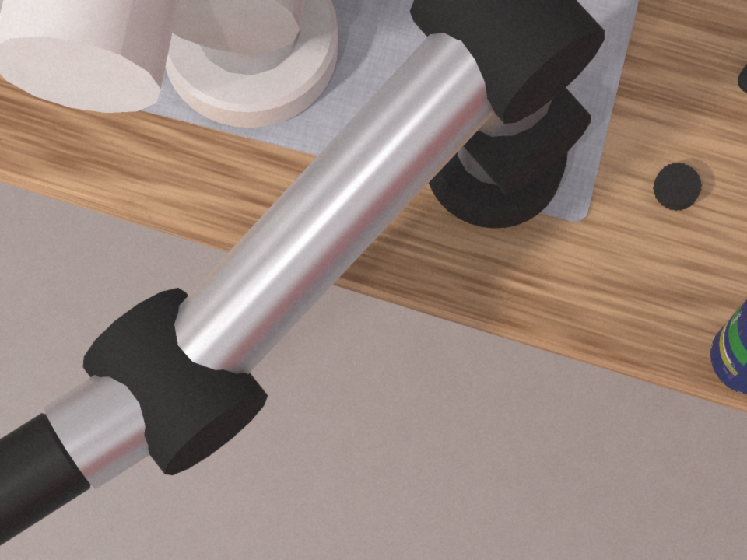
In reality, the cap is 1.2 in wide.
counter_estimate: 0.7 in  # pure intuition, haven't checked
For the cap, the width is 1.2 in.
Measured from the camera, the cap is 41.8 in away.
